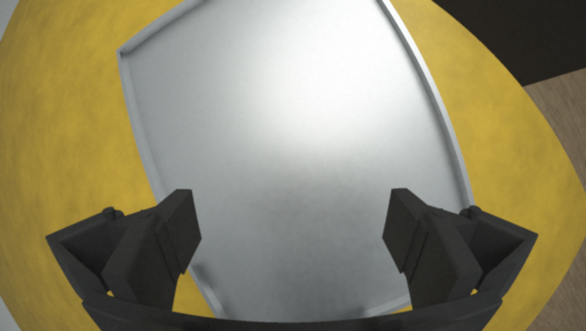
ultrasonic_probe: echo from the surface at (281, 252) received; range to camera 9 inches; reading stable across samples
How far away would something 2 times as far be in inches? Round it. 18 inches
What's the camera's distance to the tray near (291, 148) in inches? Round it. 9 inches
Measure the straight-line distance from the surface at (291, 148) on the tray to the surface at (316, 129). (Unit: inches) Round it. 1 inch
